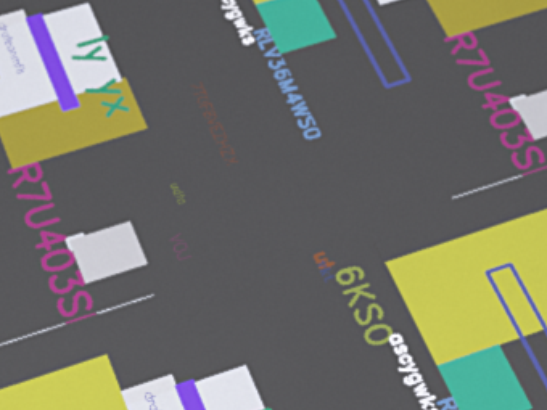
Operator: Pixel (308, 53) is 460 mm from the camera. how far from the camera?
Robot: 460 mm
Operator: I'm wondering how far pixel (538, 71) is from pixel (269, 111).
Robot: roughly 70 mm
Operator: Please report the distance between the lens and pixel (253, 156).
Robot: roughly 441 mm
